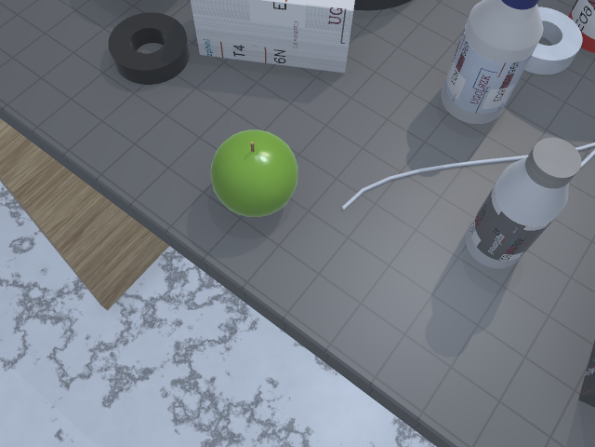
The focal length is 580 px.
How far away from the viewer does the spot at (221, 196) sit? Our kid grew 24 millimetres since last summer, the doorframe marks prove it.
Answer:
444 millimetres
